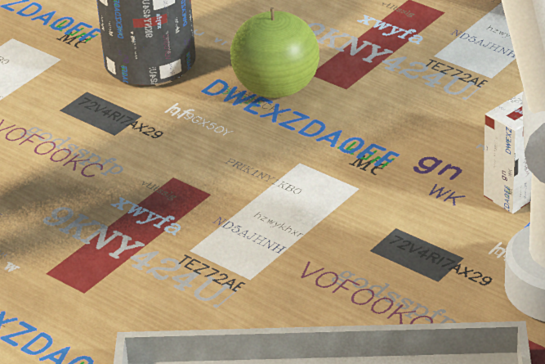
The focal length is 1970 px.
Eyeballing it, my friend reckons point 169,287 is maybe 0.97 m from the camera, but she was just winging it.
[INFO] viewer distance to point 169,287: 1.34 m
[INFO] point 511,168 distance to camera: 1.36 m
